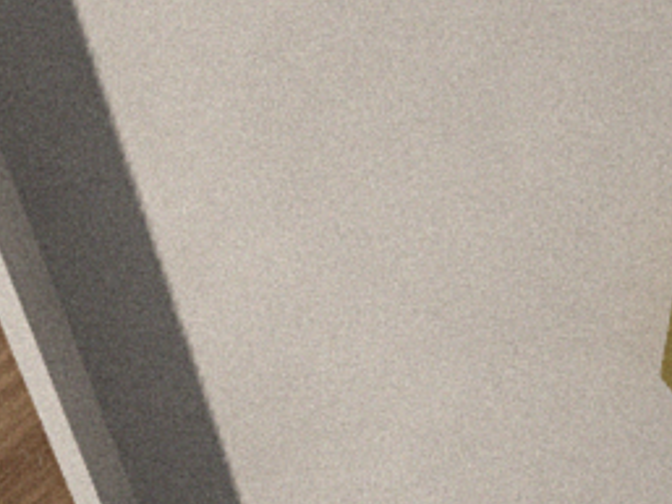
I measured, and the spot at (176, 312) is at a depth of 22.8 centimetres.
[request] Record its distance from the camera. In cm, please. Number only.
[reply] 22.8
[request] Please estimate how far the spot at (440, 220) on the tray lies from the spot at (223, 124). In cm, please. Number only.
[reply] 4.7
